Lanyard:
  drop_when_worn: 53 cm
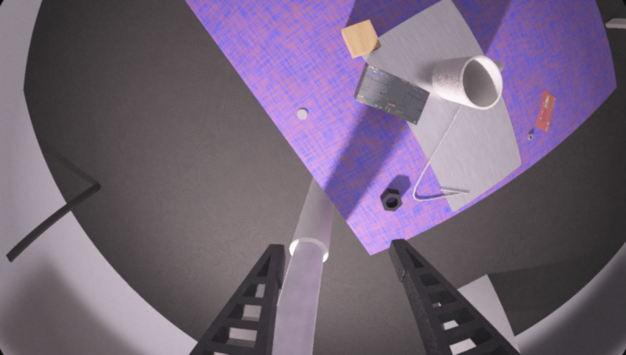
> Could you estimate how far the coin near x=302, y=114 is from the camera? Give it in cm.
38 cm
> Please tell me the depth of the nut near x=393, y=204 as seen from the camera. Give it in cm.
42 cm
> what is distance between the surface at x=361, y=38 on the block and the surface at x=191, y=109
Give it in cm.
117 cm
